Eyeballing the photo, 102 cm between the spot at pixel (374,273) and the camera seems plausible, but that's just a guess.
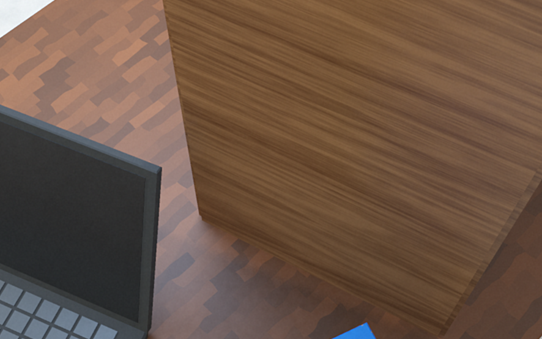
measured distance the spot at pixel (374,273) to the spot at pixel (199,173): 17 cm
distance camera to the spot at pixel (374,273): 67 cm
